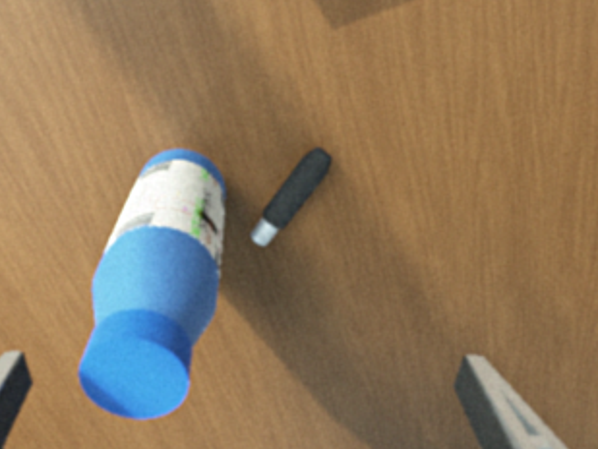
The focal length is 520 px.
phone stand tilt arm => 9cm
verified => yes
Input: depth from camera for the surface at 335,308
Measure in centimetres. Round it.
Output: 29cm
